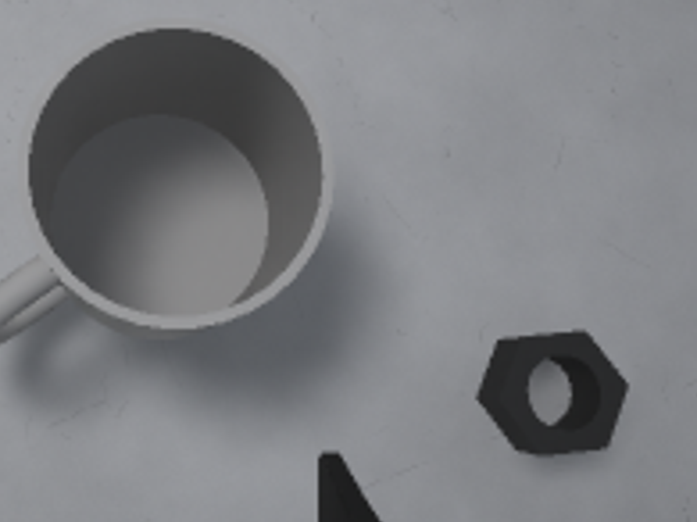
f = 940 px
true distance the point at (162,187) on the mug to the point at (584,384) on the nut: 16 cm
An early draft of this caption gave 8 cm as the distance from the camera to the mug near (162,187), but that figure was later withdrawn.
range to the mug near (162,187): 32 cm
